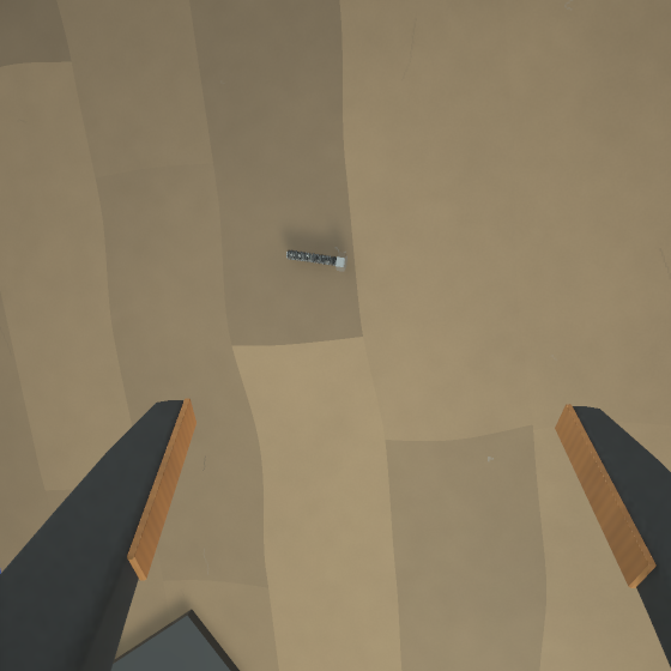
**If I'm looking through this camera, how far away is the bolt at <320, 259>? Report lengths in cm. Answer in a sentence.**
The bolt at <320, 259> has a depth from the camera of 18 cm.

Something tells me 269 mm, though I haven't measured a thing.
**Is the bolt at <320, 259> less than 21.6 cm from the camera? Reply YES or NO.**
YES

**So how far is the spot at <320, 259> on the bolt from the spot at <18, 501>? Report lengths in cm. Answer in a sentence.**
Going straight from the spot at <320, 259> on the bolt to the spot at <18, 501> covers 20.5 cm.

